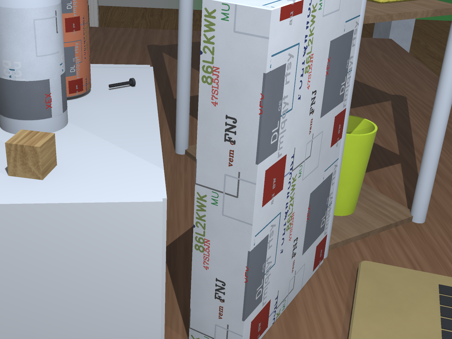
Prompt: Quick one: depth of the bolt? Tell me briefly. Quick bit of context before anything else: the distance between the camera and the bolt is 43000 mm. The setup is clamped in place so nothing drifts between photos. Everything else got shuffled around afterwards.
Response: 43000 mm can't be right. It looks like about 709 mm.

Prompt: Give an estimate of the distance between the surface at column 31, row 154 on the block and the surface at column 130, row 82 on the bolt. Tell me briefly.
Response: About 245 mm apart.

